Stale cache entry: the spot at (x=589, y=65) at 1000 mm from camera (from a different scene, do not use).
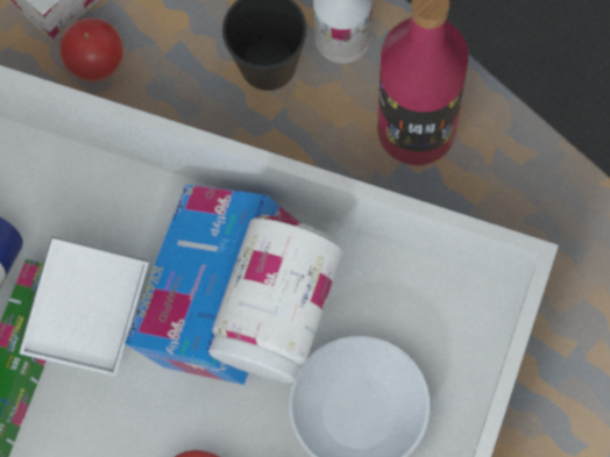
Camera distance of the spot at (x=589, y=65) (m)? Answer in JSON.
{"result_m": 2.64}
